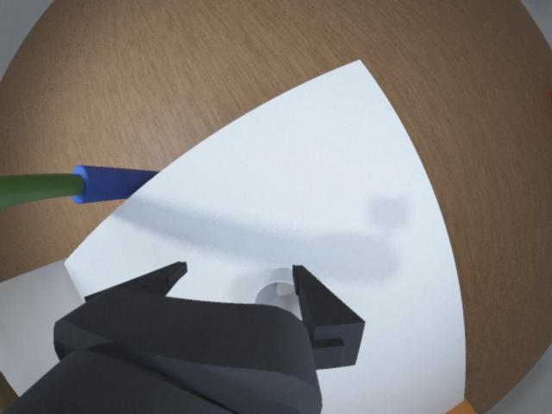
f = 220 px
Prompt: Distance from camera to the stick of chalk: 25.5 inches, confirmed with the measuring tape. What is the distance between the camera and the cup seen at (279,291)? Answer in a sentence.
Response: It's roughly 14.3 inches from the lens.

